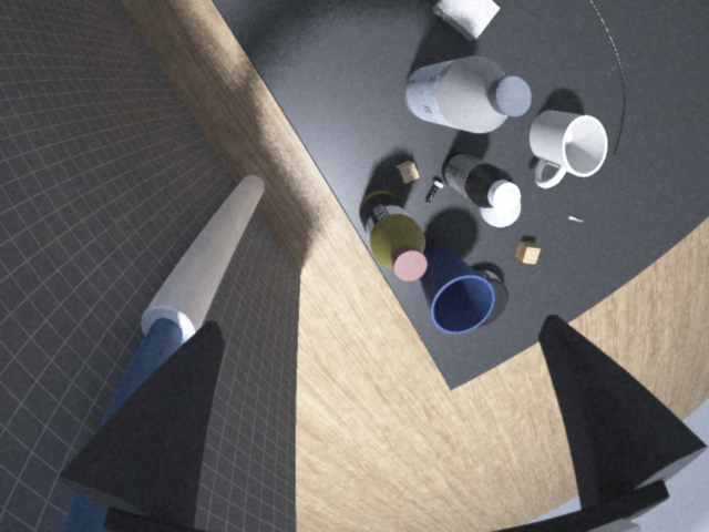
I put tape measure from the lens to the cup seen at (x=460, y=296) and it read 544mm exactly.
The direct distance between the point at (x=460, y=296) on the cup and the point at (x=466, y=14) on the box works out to 415mm.
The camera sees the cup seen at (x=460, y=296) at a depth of 544mm.
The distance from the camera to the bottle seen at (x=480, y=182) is 409mm.
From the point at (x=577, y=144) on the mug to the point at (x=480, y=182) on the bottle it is 253mm.
